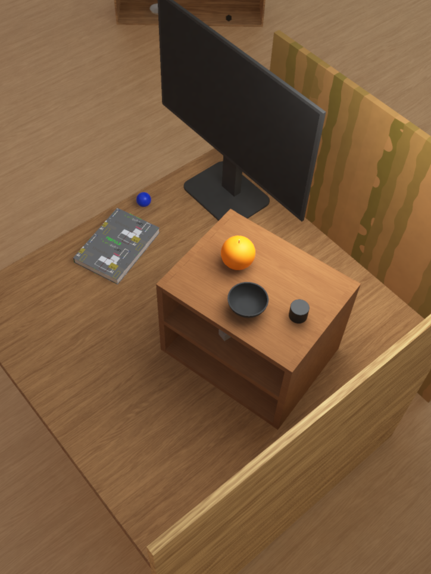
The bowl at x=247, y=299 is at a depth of 1.5 m.
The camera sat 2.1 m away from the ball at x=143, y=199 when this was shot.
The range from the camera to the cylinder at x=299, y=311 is 1.5 m.
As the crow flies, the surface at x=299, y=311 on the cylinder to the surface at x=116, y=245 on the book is 0.7 m.
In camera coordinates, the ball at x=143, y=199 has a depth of 2.1 m.
